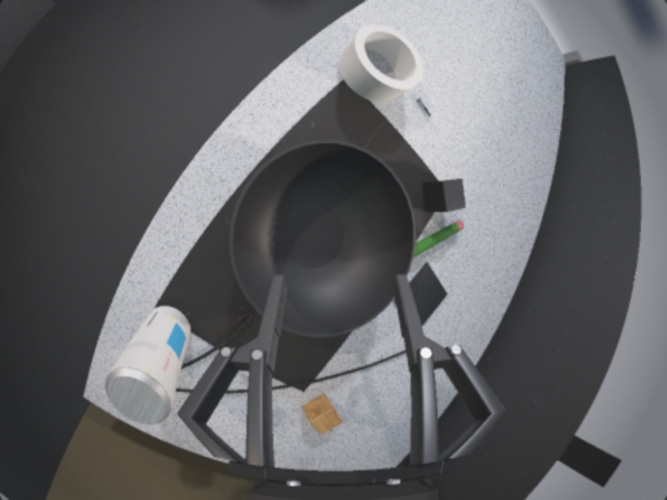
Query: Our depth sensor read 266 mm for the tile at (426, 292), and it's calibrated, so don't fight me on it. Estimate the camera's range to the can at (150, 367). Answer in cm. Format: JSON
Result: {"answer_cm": 9.7}
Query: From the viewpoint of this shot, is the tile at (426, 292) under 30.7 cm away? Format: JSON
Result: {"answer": true}
